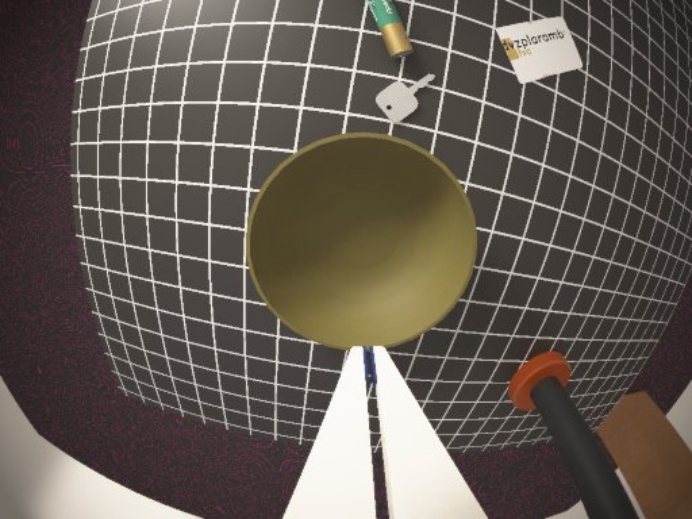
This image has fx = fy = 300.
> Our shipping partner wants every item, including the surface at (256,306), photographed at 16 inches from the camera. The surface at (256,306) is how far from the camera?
approx. 11.1 inches
